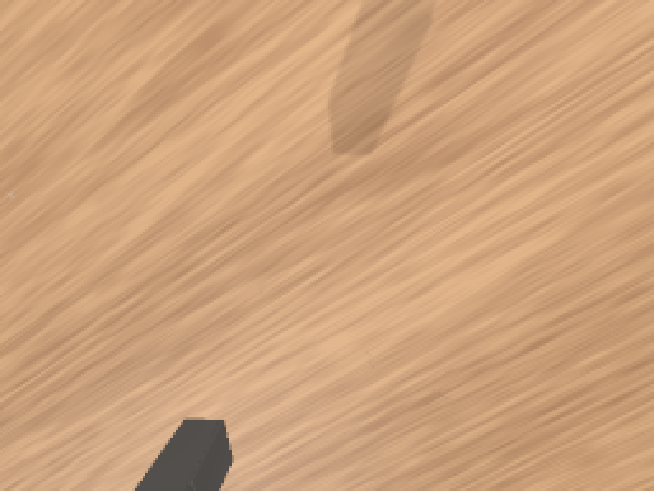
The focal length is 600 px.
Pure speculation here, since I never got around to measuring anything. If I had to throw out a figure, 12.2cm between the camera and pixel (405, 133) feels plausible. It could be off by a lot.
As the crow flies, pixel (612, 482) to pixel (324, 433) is 9.5cm.
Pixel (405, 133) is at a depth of 14.5cm.
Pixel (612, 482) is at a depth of 17.7cm.
